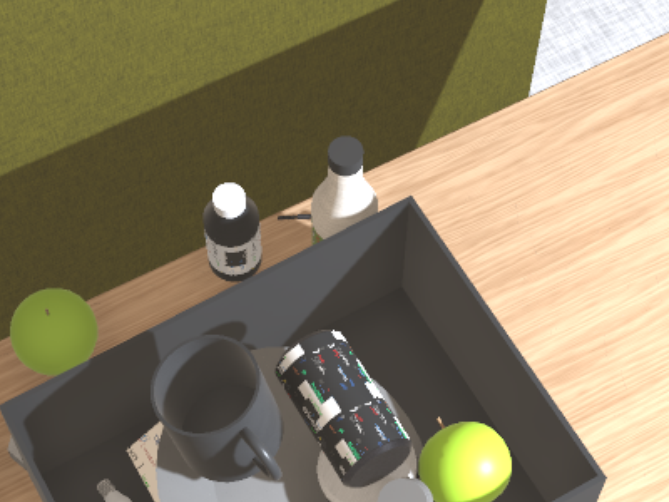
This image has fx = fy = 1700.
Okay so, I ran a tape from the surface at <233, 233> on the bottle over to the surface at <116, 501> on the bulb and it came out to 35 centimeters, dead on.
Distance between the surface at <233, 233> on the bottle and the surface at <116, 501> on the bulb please 35 centimeters.
